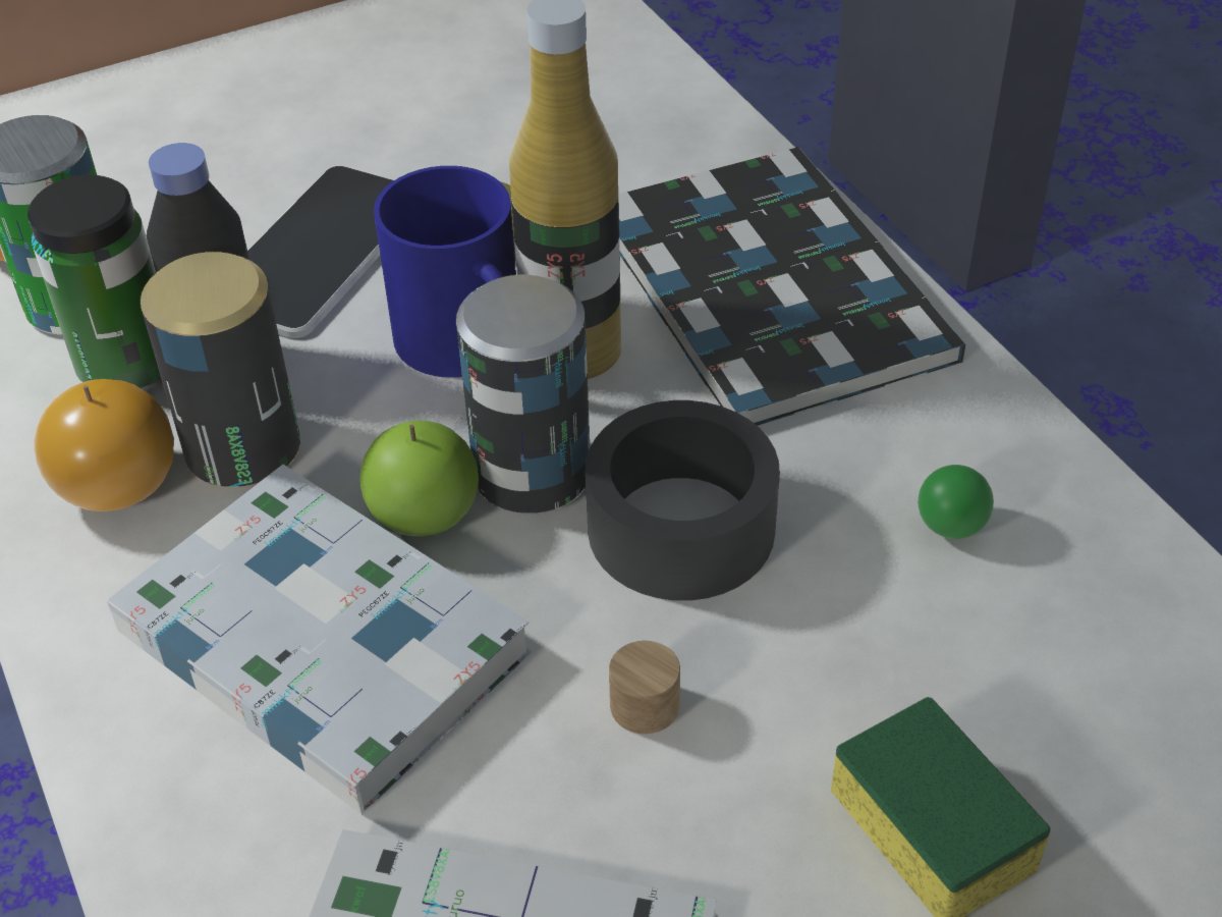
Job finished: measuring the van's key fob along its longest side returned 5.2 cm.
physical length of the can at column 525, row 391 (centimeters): 13.2
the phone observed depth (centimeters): 107.4
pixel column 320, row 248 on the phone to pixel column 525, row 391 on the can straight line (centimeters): 28.7
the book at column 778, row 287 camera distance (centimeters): 102.7
